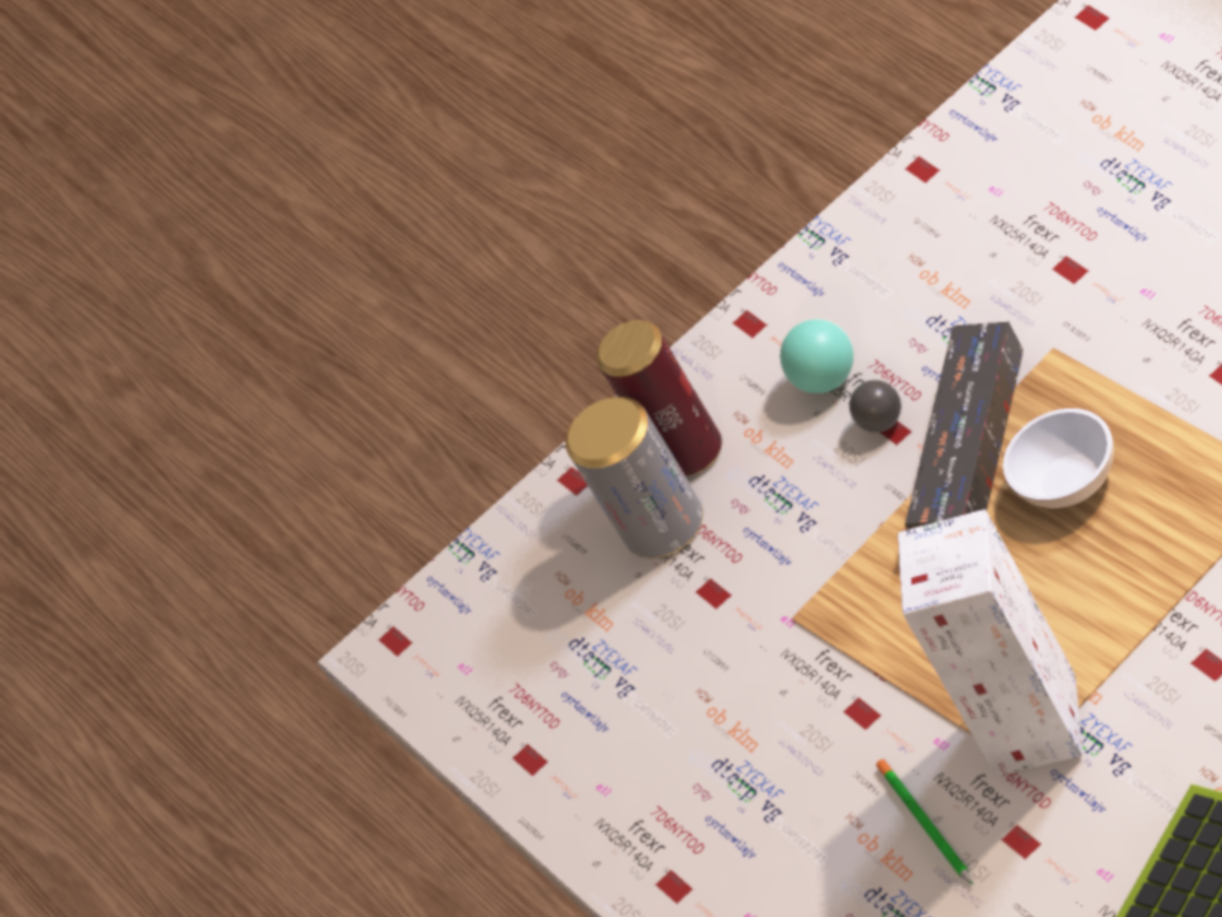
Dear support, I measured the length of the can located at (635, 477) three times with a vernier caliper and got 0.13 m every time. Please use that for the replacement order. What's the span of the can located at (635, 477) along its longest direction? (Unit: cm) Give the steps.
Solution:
Physical size = 13.0 cm, as given
No estimate is needed, so the answer is 13.0 cm.
